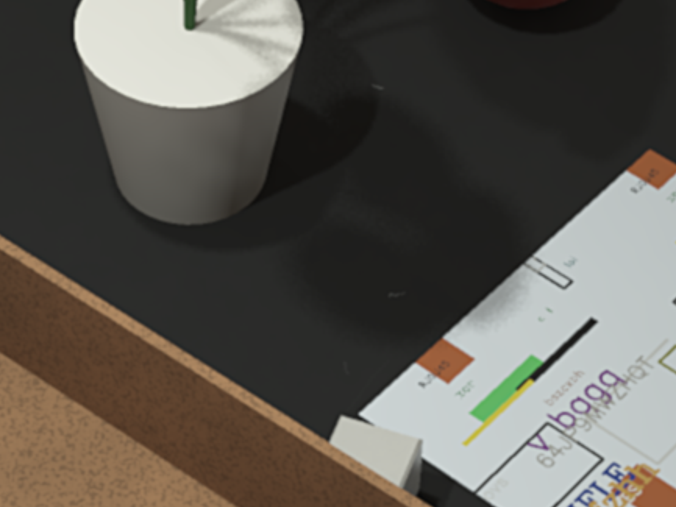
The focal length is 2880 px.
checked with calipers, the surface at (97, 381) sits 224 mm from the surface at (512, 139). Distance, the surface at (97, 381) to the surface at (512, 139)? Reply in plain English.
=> Using the given value, 224 mm.
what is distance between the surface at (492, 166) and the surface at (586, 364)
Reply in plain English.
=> 110 mm
